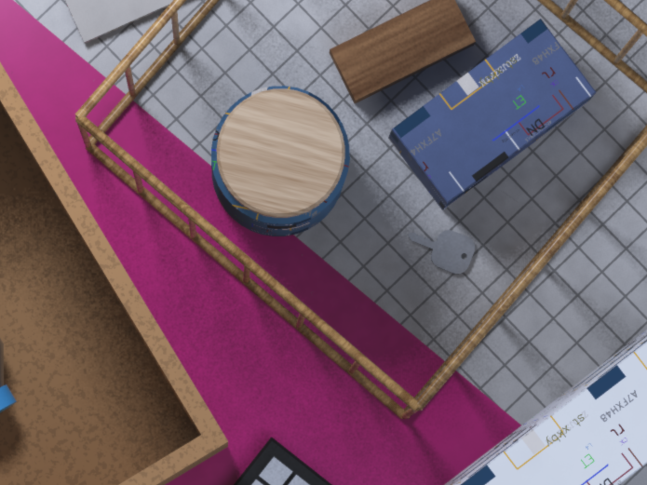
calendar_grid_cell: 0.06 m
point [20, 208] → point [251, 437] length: 0.22 m
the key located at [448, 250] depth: 3.16 m
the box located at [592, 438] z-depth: 2.86 m
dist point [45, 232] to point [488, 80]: 0.32 m
